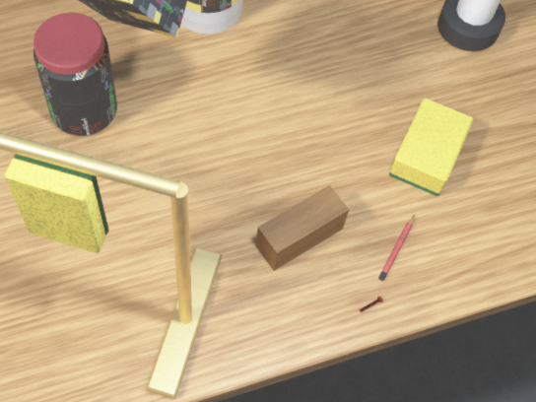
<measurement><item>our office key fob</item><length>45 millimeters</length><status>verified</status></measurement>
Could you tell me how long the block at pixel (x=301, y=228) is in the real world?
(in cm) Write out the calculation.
Depth ≈ 89.5 cm
Edges: (260, 252), (343, 202)
Apparent size = sqrt((343 - 260)^2 + (252 - 202)^2) = 97 px
Focal length ≈ 840 px
Actual size = depth * apparent size / focal length = 89.5 * 97 / 840 = 10.3 cm
